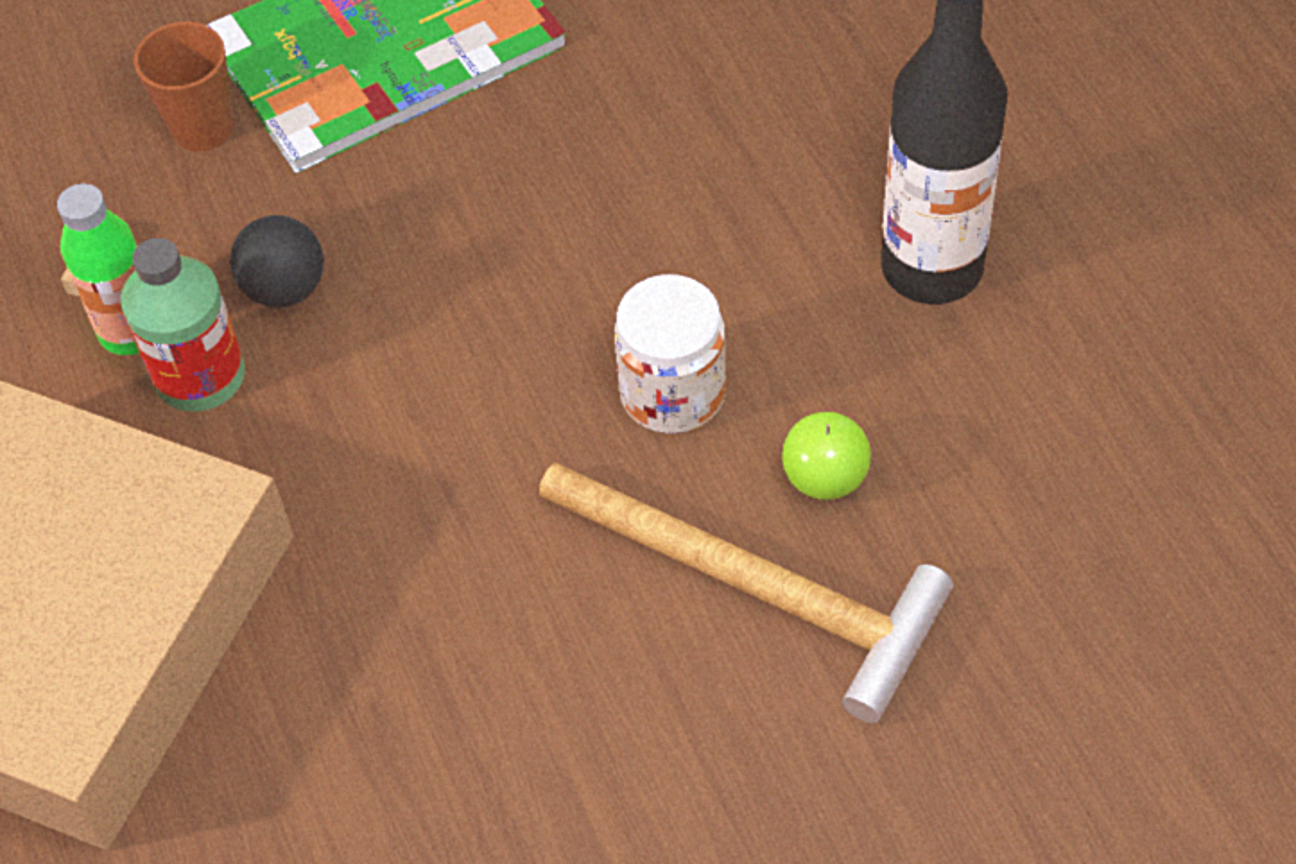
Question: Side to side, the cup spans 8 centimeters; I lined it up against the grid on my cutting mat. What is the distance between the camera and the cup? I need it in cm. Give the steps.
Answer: True size ≈ 8.0 cm, as given
Endpoints: (154, 104), (227, 67)
Size in pixels = √((227 − 154)² + (104 − 67)²) = 82 px
Focal length ≈ 2220 px
Depth = focal length × true size ÷ size in pixels = 2220 × 8.0 ÷ 82 = 216.6 cm
